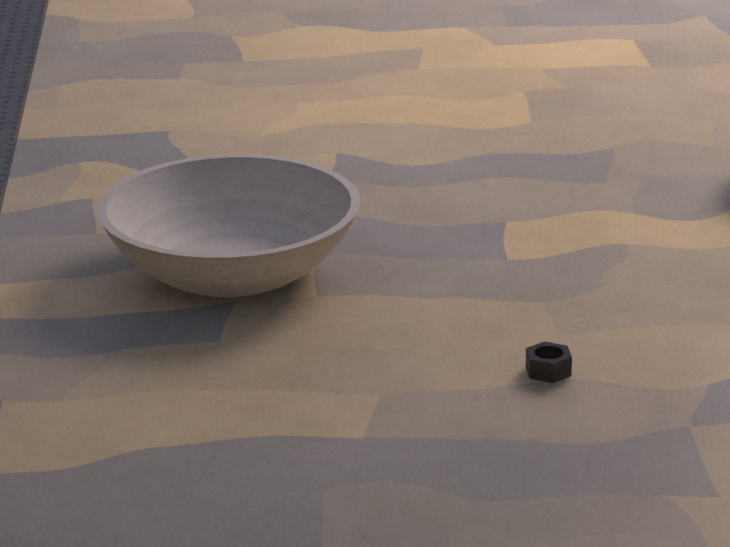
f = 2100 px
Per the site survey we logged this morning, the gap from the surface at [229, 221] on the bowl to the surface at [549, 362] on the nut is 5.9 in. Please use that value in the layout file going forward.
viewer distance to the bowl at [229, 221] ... 28.8 in
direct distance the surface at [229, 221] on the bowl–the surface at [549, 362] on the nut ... 5.9 in
